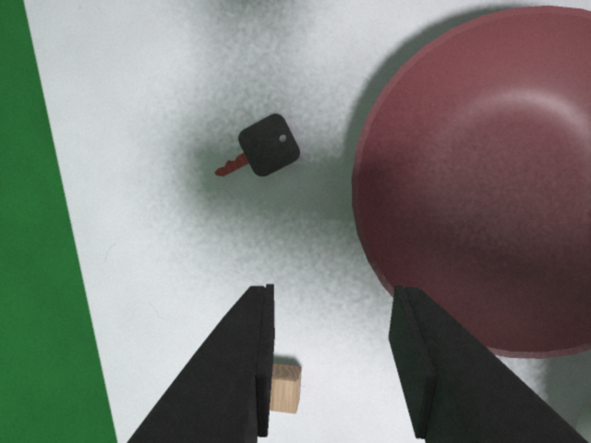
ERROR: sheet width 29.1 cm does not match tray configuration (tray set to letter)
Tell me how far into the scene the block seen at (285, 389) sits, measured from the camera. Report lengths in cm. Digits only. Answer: 21.8
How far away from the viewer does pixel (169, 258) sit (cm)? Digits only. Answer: 24
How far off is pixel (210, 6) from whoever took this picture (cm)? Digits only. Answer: 22.7
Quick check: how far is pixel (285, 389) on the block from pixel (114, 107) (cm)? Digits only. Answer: 17.5
